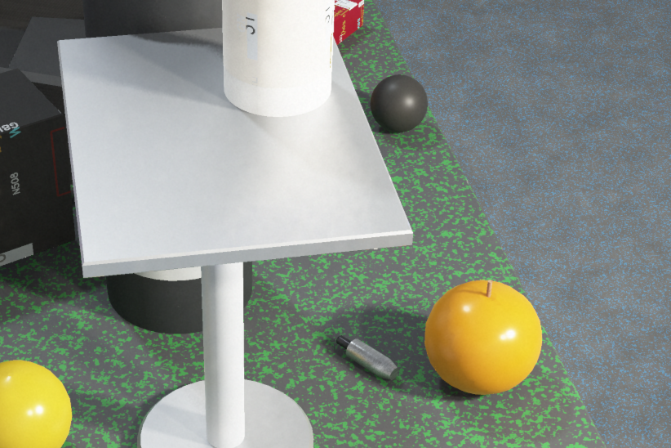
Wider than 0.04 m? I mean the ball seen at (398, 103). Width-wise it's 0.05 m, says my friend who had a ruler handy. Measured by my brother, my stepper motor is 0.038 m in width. yes
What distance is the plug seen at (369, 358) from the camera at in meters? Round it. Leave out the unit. 1.06
